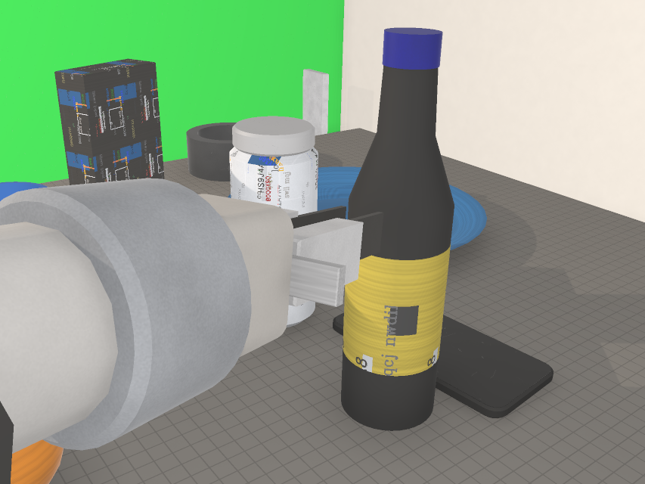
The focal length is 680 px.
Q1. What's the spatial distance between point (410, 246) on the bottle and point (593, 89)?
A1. 291.4 centimeters

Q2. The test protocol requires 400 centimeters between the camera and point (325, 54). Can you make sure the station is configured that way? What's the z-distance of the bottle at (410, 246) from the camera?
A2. 36.7 centimeters

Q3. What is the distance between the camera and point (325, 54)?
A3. 402.8 centimeters

